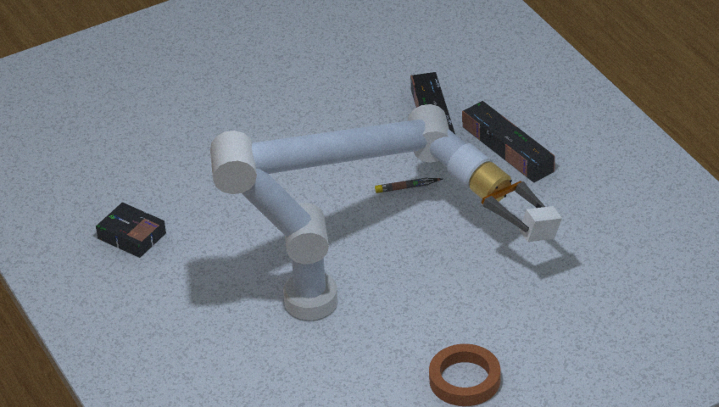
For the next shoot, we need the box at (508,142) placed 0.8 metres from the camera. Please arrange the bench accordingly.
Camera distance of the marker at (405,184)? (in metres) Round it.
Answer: 3.4
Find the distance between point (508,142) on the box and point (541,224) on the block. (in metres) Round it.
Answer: 0.3
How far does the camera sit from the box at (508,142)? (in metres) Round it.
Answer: 3.5
